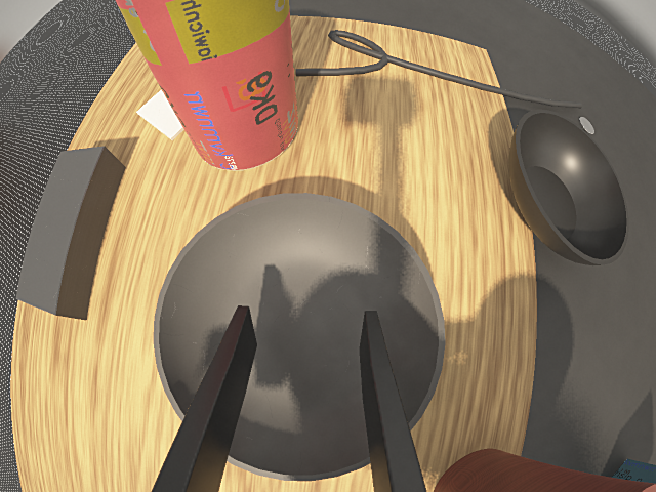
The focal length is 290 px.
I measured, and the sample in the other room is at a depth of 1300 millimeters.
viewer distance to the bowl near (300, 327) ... 133 millimeters.
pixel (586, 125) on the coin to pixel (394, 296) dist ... 270 millimeters.
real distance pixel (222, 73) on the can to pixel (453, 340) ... 159 millimeters.
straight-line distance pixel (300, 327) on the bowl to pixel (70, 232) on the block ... 138 millimeters.
